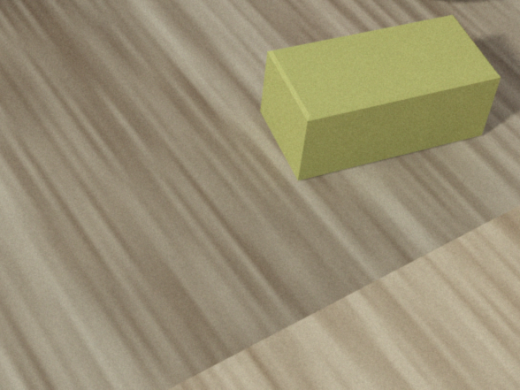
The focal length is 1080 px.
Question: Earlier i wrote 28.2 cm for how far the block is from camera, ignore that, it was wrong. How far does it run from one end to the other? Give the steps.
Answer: Depth ≈ 28.1 cm
Endpoints: (265, 120), (491, 66)
Apparent span = sqrt((491 - 265)^2 + (120 - 66)^2) = 232 px
Real span = depth * apparent span / focal length = 28.1 * 232 / 1080 = 6.0 cm
